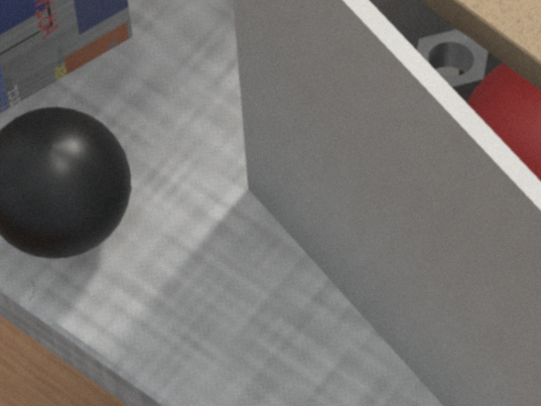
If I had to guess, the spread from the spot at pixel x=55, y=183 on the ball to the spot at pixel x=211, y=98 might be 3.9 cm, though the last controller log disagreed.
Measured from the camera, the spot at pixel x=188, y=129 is 123.3 cm away.
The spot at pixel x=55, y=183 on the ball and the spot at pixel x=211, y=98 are 9.9 cm apart.
